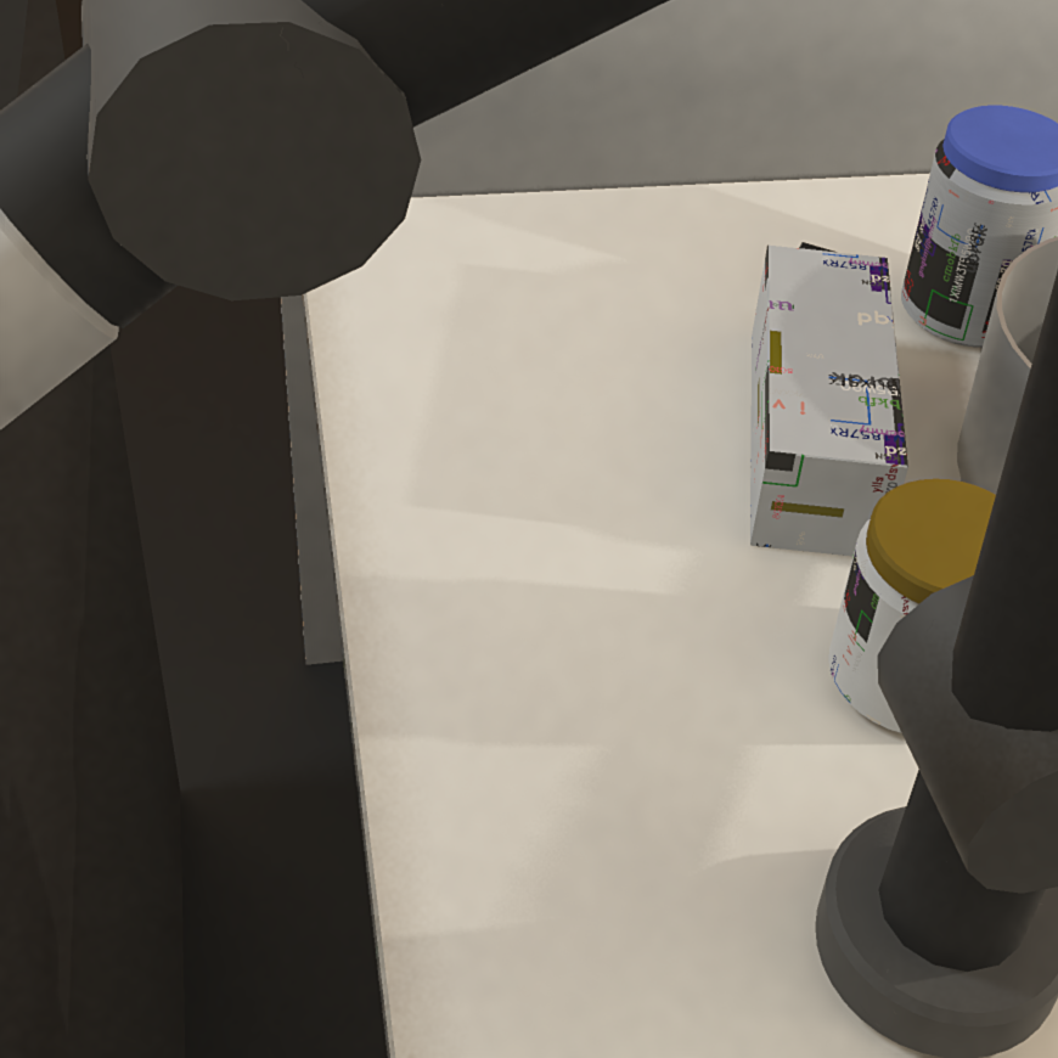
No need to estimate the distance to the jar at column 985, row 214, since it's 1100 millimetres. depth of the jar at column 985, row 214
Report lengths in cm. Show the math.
Depth = 110.0 cm (your figure)
So the depth is 110.0 cm.
